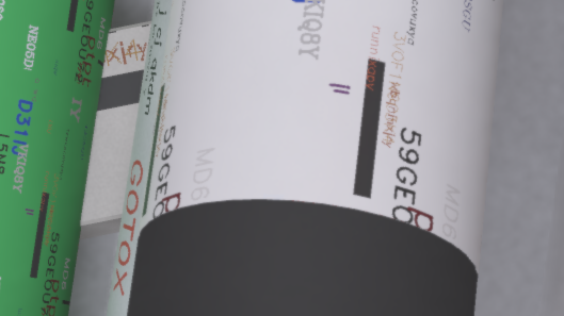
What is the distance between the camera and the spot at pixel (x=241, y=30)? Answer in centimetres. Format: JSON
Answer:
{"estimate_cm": 38.4}
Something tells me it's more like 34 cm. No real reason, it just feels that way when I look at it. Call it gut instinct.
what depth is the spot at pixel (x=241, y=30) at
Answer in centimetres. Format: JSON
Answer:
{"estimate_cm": 38.4}
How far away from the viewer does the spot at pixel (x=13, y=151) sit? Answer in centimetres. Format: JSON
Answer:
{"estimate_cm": 48.4}
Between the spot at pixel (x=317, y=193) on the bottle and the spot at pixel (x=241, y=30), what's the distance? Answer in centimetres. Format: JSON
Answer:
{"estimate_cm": 3.4}
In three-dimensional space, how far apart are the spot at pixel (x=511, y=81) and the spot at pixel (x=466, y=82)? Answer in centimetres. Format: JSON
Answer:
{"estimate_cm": 16.1}
